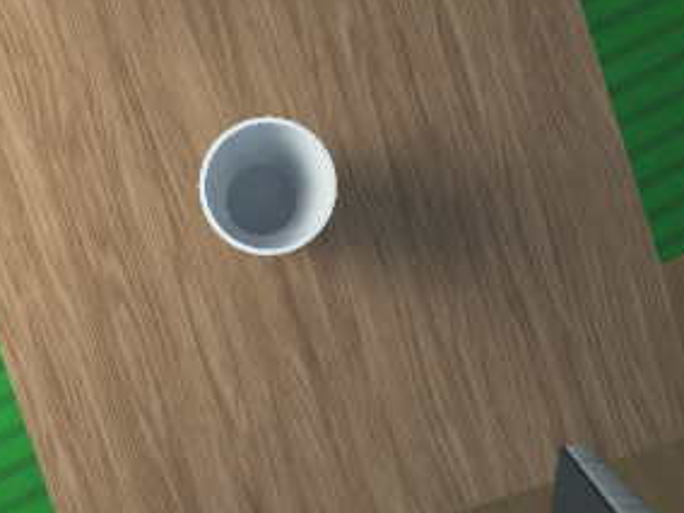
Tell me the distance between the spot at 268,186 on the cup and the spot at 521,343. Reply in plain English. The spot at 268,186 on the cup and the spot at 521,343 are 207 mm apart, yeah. I get 207 mm.
